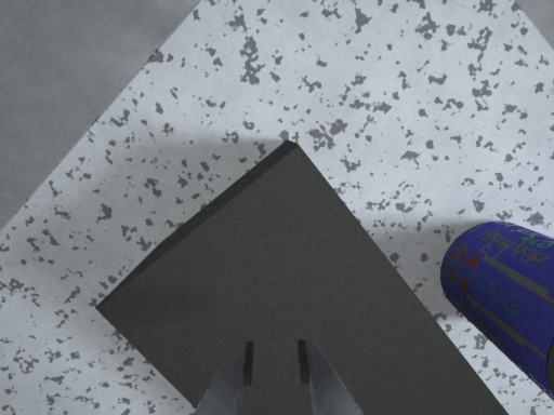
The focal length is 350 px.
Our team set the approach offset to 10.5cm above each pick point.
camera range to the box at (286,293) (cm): 15.6
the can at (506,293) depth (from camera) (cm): 18.8
